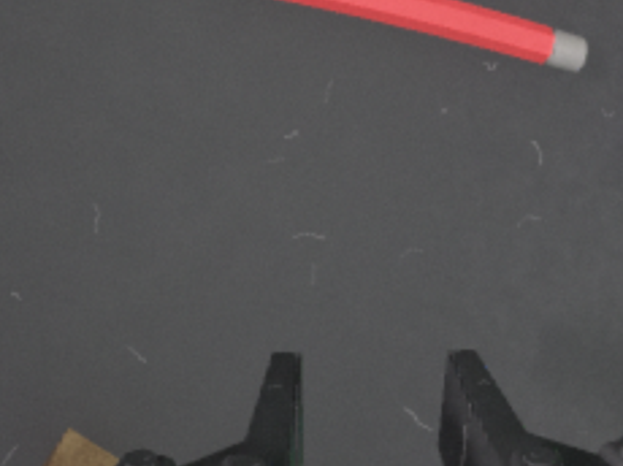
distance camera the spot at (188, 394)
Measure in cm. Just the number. 19.3
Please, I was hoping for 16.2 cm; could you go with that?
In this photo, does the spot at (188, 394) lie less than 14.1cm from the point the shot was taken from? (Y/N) N
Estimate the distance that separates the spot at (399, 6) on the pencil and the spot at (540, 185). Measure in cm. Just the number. 6.8
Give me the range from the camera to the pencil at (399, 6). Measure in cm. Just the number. 14.5
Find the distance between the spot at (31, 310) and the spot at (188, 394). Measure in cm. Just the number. 5.7
